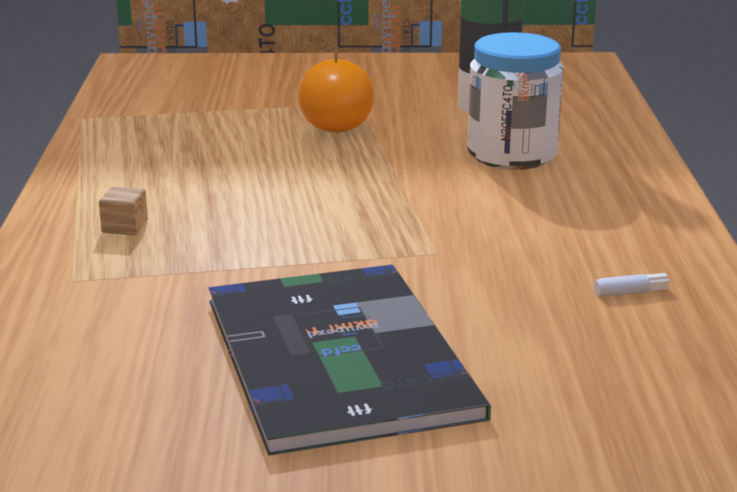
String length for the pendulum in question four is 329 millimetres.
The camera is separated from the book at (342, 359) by 836 millimetres.
